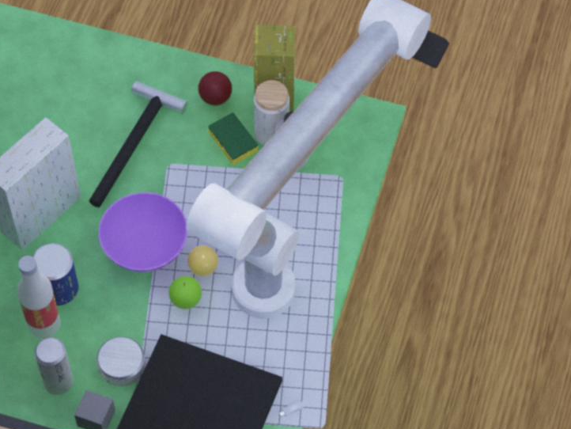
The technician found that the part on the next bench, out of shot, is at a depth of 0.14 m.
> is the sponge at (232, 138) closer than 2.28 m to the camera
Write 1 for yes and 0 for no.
0
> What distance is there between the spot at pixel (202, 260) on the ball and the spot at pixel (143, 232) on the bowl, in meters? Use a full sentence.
The direct distance between the spot at pixel (202, 260) on the ball and the spot at pixel (143, 232) on the bowl works out to 0.15 m.
